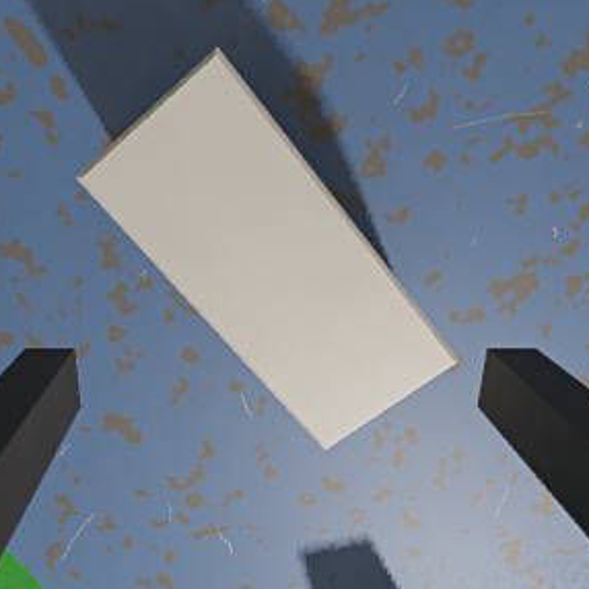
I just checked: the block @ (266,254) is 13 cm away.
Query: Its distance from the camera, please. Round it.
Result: 13 cm.
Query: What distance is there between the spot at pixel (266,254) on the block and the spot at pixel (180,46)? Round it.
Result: 8 cm.
